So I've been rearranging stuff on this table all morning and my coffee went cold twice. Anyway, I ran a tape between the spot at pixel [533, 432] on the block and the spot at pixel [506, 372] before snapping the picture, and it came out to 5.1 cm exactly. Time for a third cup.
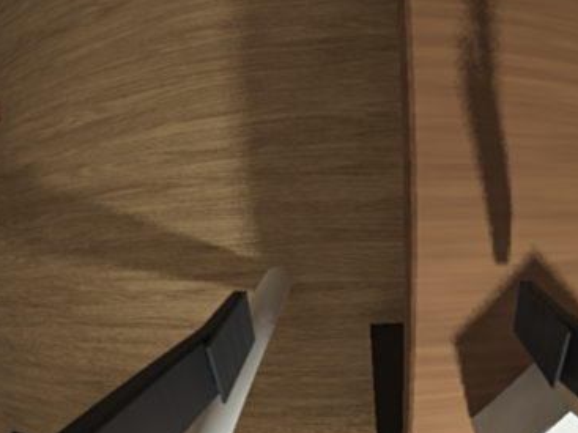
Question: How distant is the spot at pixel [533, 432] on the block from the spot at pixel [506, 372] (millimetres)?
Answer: According to the information above, 51 mm.

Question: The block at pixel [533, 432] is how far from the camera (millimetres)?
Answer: It's 153 mm away.

